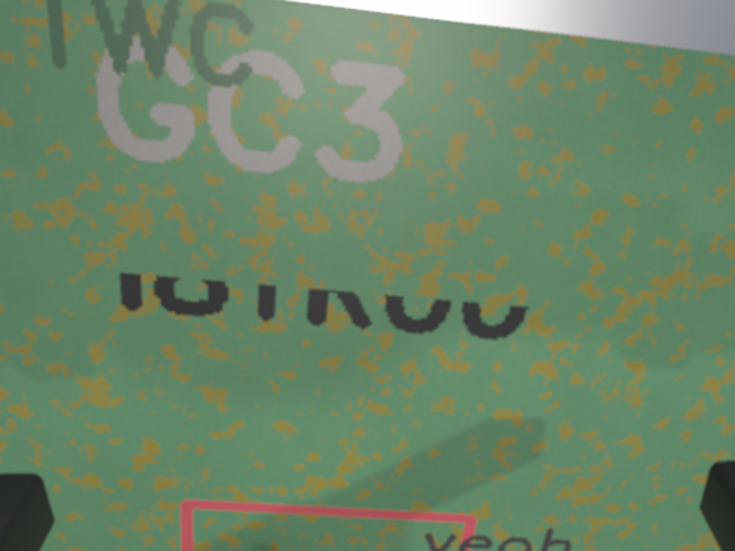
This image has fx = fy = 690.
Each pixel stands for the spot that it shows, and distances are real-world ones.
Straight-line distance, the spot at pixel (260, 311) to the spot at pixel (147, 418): 3 centimeters.
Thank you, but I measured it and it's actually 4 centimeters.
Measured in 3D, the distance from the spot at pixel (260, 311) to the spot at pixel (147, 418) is 4 centimeters.
